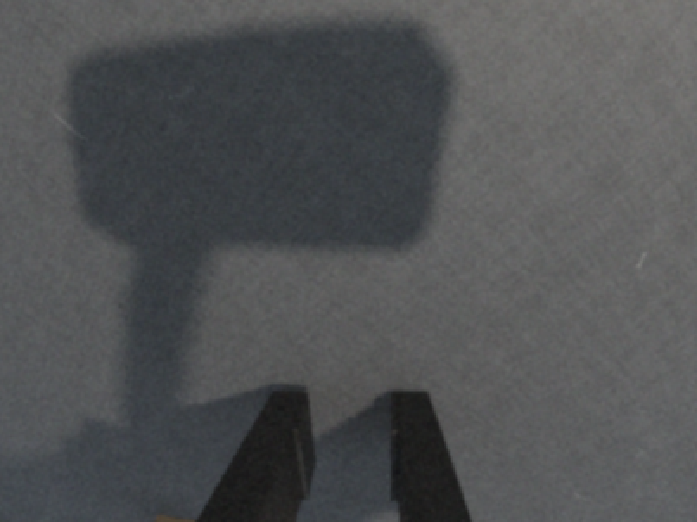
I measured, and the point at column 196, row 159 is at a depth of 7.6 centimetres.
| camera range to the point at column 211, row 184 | 7.8 centimetres |
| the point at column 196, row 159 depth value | 7.6 centimetres |
